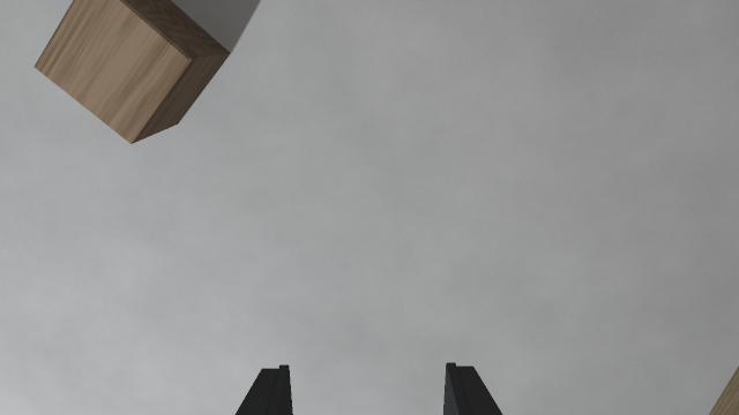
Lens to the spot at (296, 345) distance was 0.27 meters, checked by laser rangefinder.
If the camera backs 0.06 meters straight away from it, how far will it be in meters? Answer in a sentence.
It works out to 0.33 meters.

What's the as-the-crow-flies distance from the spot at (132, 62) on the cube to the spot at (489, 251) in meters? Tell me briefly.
Straight line: 0.181 meters.

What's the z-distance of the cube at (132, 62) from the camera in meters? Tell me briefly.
Depth: 0.175 meters.

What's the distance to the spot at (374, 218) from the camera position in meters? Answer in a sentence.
The depth is 0.239 meters.

